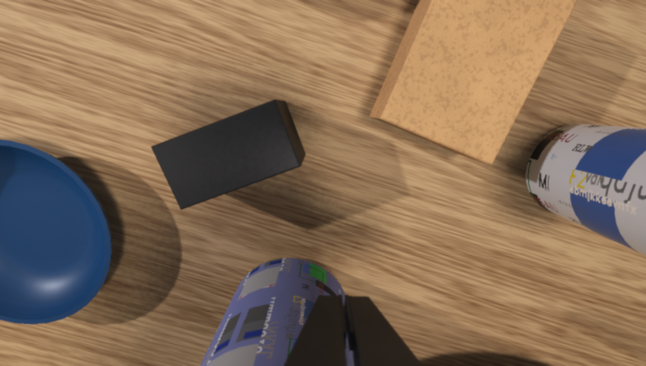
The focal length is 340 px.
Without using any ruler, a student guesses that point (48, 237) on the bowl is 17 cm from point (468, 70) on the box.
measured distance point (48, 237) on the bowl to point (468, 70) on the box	25.4 cm
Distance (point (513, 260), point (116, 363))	27.3 cm
